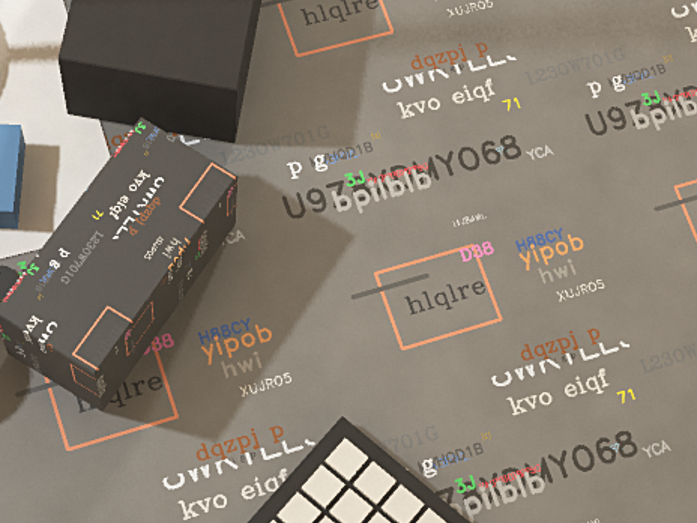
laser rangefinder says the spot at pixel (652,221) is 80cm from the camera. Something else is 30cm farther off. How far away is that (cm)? It works out to 110cm.
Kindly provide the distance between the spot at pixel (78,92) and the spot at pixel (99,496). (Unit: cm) 18cm
